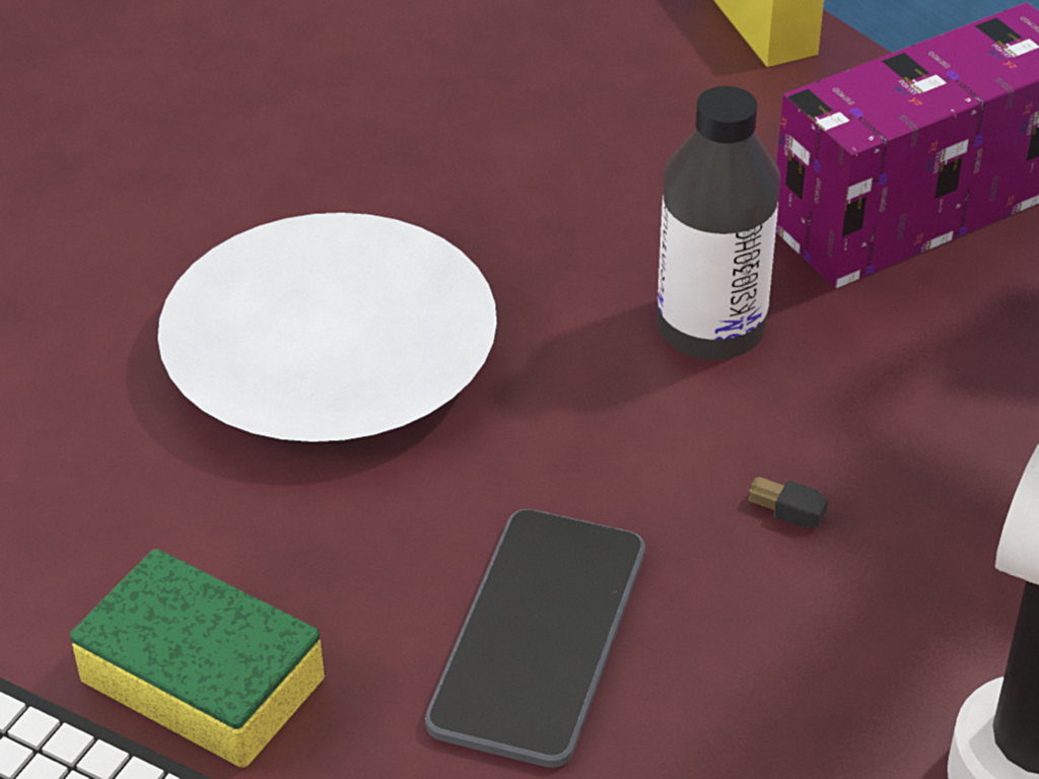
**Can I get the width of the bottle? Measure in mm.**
Approx. 58 millimetres

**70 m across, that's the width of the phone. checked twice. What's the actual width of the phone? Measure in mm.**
That 70 m doesn't fit this picture. I'd estimate 70 millimetres.

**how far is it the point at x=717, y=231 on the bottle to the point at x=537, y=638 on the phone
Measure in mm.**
Approx. 232 millimetres

